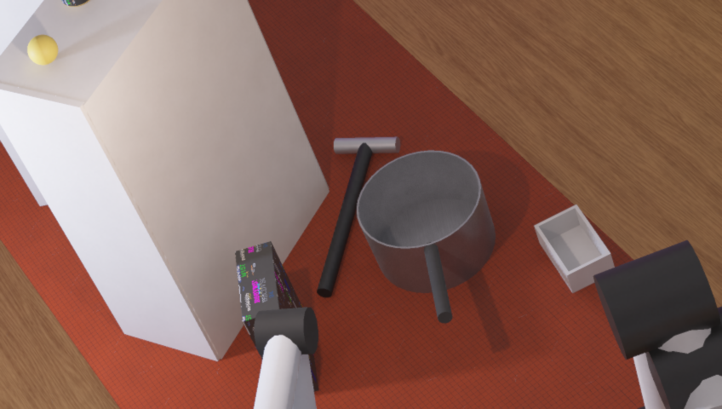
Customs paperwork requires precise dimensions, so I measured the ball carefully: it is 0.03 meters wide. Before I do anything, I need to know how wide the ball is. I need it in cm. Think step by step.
True span = 3.0 cm (your figure)
No estimate is needed, so the answer is 3.0 cm.
